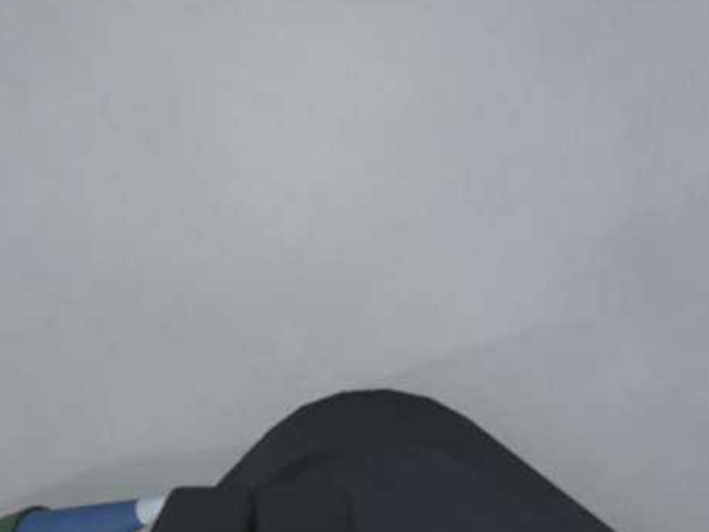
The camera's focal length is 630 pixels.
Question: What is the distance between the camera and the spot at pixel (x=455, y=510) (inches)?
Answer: 4.3 in

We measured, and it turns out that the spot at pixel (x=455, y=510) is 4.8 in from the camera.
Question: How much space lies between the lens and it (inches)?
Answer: 4.8 in

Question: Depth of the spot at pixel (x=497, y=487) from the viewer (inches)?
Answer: 4.1 in

